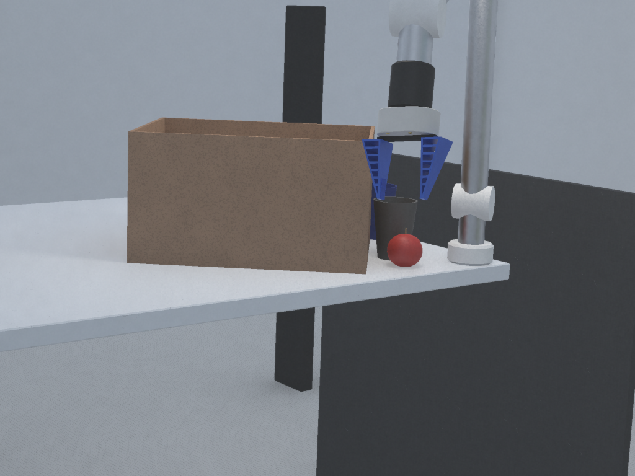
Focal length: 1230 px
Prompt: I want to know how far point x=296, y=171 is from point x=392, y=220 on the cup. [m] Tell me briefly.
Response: Around 0.22 m.

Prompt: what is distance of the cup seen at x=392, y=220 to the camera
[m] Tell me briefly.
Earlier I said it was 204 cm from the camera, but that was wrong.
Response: The camera is 2.13 m from the cup seen at x=392, y=220.

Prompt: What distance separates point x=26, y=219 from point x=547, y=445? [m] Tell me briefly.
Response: Around 1.18 m.

